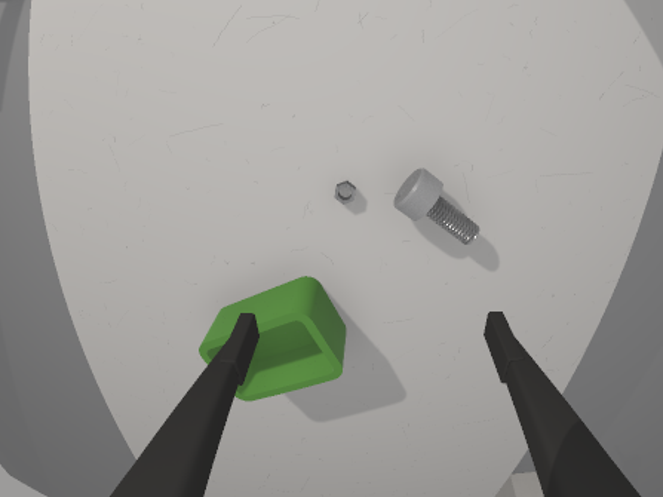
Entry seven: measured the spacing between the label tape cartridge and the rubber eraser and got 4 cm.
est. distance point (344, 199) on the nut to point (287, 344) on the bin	17 cm
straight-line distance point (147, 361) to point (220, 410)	42 cm
